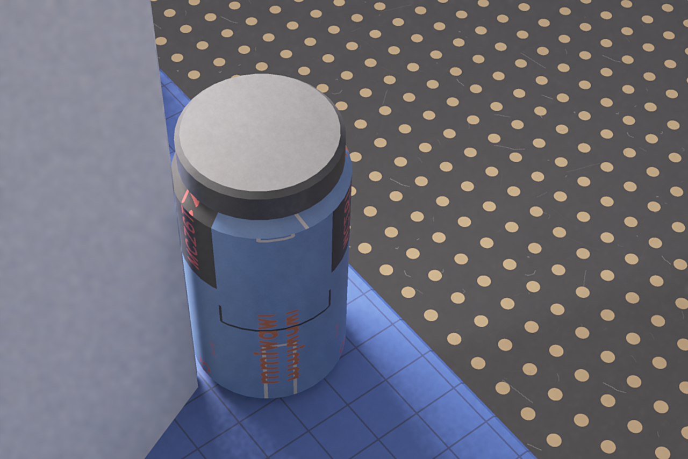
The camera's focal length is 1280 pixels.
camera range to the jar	444 mm
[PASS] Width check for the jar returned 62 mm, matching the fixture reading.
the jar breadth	62 mm
